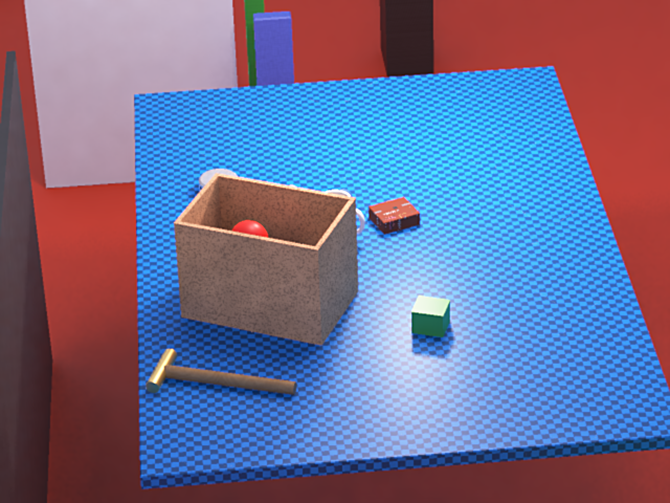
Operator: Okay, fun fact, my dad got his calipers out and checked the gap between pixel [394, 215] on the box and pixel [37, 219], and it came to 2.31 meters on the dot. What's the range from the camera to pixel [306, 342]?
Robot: roughly 5.59 meters
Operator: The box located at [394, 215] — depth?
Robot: roughly 6.01 meters
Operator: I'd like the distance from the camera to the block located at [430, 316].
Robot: roughly 5.56 meters
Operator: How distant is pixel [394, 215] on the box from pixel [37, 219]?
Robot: 2.31 meters
